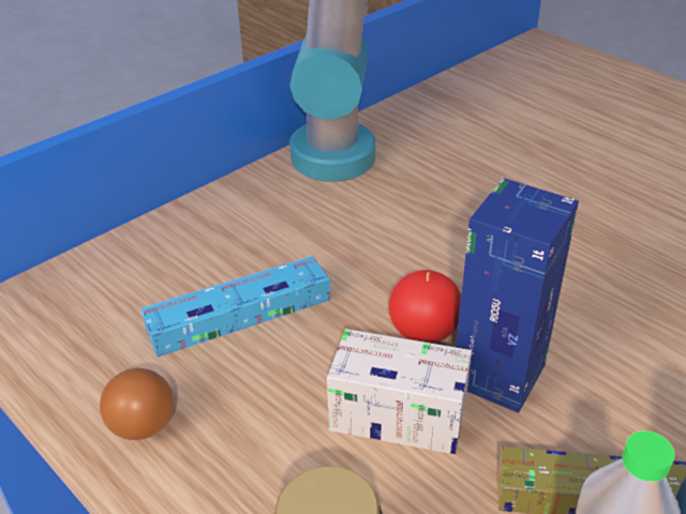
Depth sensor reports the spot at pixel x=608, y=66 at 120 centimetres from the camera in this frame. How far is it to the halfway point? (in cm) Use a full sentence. That comes to 60 centimetres.
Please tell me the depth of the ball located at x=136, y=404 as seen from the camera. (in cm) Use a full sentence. The scene depth at the ball located at x=136, y=404 is 64 centimetres.
